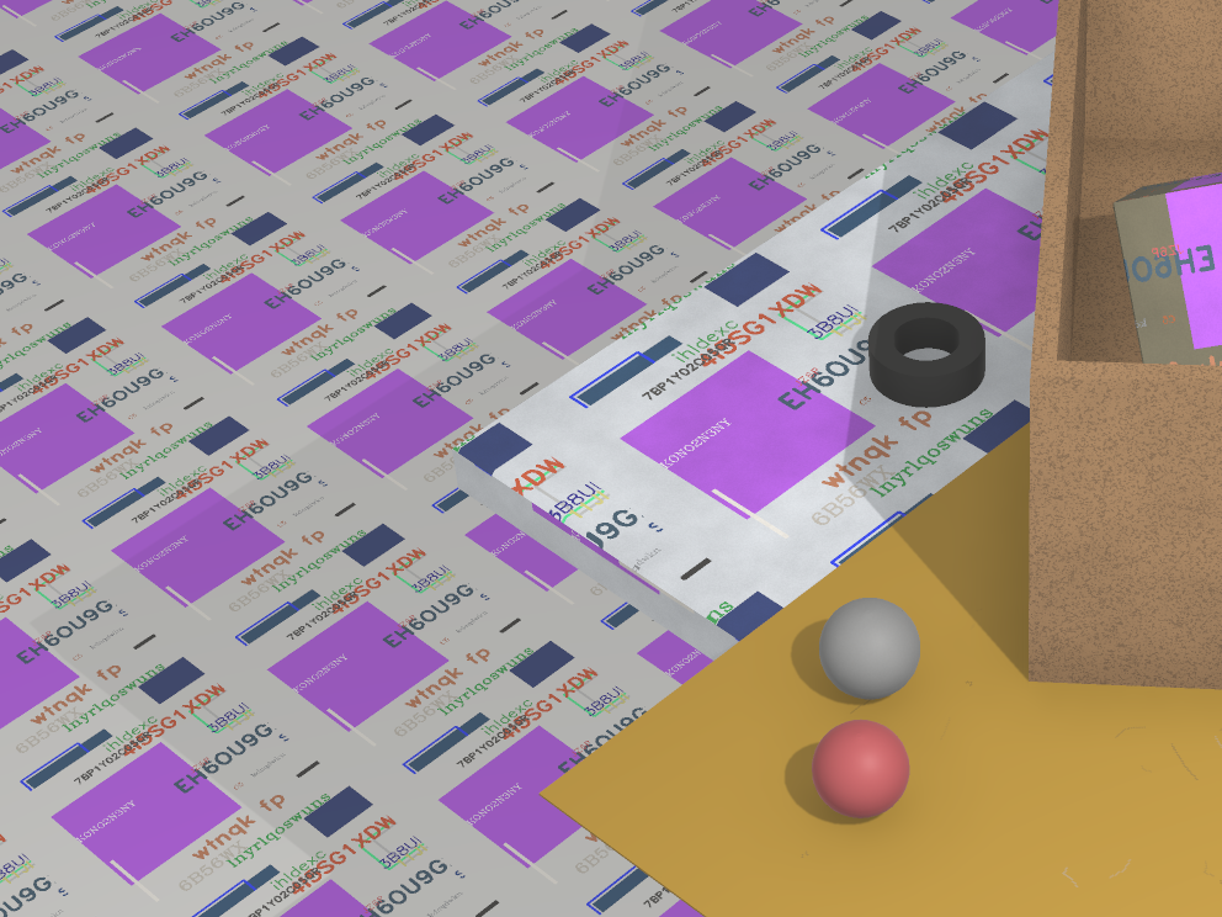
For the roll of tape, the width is 0.2 feet.
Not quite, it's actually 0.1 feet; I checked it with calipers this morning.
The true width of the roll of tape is 0.1 feet.
